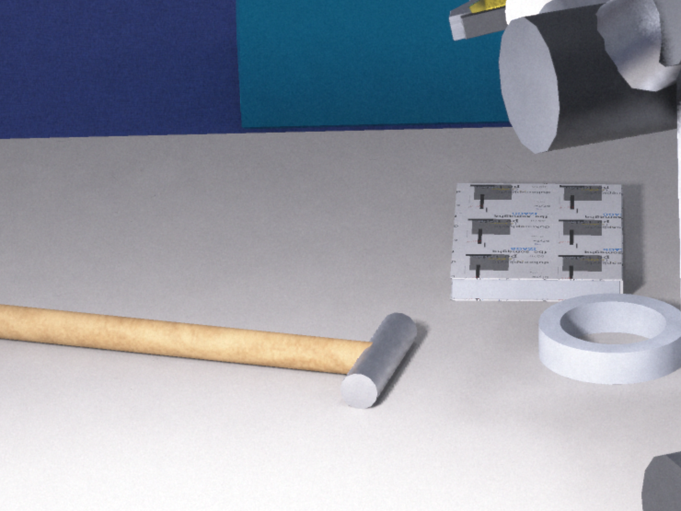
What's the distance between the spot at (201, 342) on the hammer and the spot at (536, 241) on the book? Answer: Straight line: 0.3 m.
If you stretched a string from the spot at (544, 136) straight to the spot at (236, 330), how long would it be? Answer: I'd say 0.57 m.
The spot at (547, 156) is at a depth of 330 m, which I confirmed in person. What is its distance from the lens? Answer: I think there's been a mix-up: it looks like 3.9 m, not 330 m.
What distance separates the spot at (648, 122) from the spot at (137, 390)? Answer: Estimated: 0.61 m.
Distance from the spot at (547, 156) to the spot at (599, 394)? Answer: About 0.45 m, straight-line.
